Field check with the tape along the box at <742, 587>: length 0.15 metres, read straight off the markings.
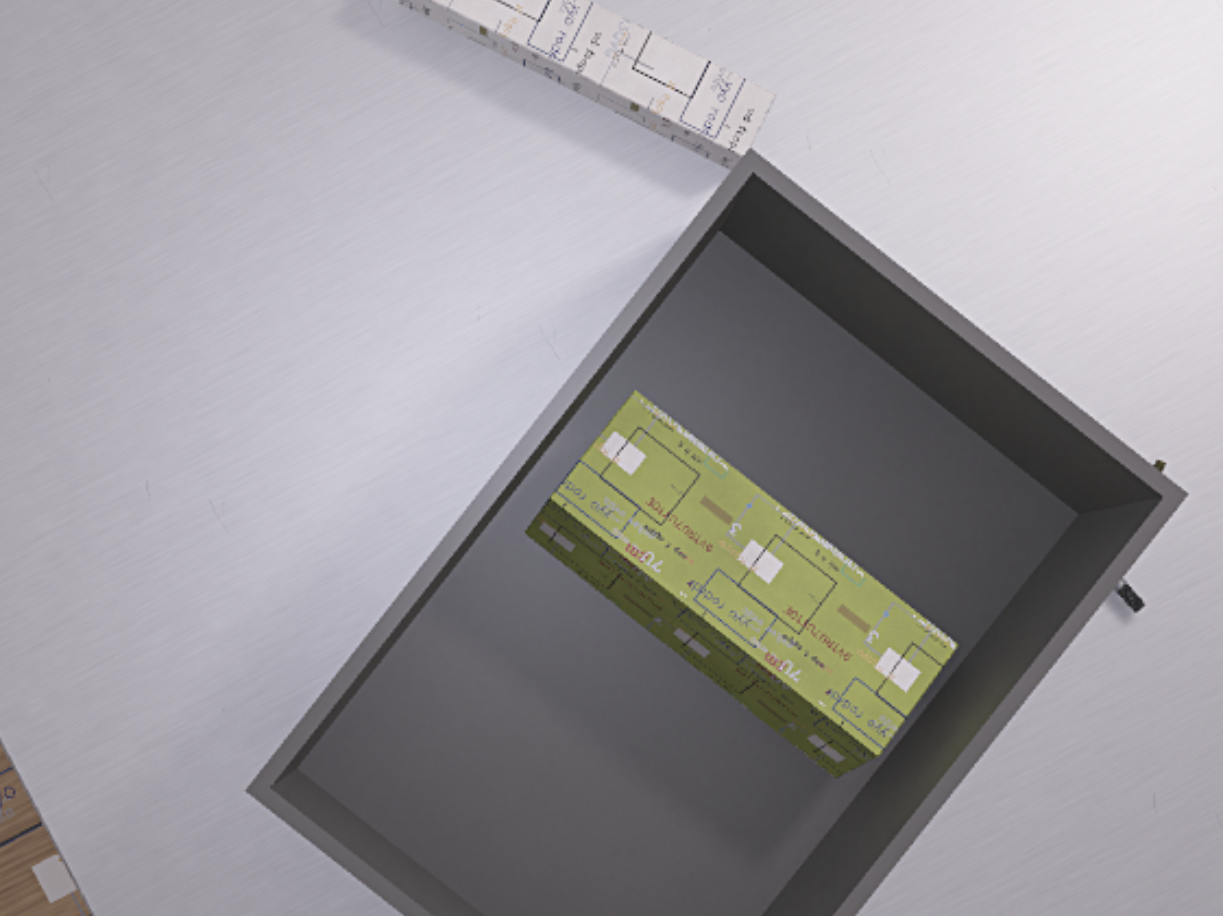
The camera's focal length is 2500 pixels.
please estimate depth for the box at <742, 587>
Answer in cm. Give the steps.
True size = 15.0 cm (your figure)
Endpoints: (578, 460), (905, 718)
Size in the image = sqrt((905 - 578)**2 + (718 - 460)**2) = 417 px
Depth = focal length * true size / size in the image = 2500 * 15.0 / 417 = 89.9 cm
